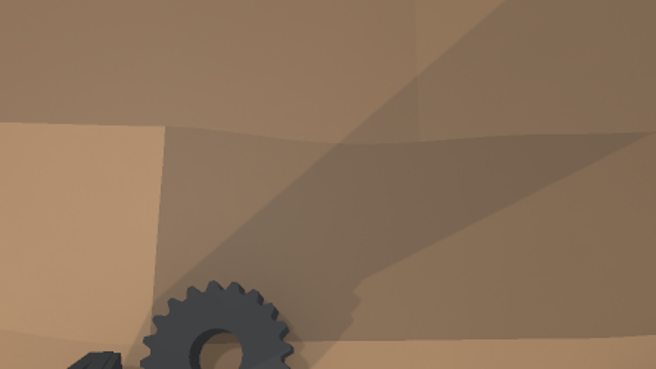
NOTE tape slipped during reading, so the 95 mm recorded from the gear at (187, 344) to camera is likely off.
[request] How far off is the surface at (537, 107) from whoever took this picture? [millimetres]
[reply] About 141 mm
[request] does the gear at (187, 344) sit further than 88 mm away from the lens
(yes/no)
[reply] Yes
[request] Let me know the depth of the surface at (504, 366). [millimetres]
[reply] About 127 mm
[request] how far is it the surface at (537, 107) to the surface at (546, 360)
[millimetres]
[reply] About 51 mm
